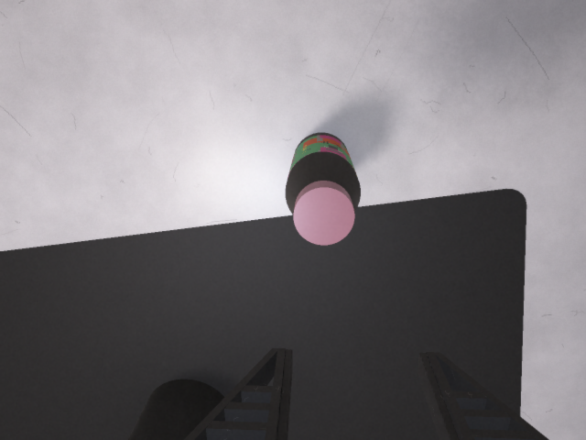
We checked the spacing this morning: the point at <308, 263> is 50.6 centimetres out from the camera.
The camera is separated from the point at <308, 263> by 50.6 centimetres.
